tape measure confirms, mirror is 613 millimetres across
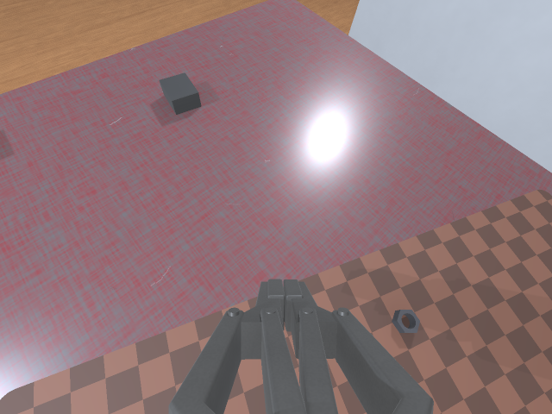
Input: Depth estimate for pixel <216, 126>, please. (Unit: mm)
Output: 279
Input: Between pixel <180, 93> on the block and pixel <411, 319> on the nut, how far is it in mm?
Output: 297
